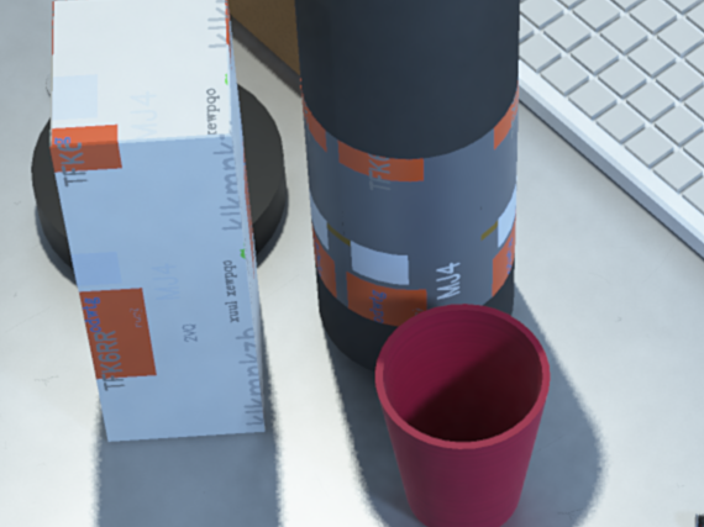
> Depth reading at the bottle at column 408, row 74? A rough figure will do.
41 inches
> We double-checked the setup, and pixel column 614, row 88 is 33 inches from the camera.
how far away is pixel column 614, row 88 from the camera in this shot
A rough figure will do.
33 inches
